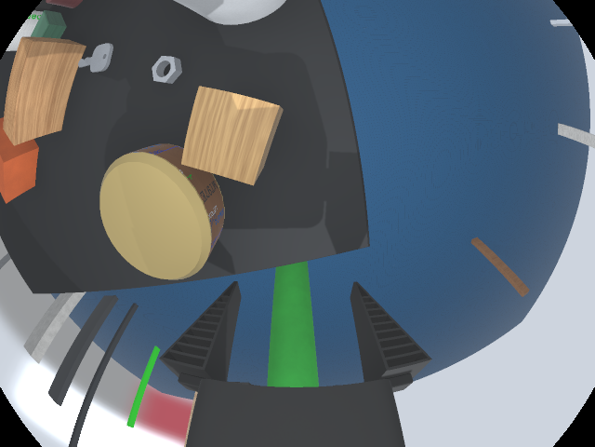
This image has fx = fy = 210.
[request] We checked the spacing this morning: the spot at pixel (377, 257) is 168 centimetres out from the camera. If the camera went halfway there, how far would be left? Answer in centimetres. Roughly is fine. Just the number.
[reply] 84
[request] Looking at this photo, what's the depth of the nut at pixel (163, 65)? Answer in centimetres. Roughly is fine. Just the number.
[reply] 11
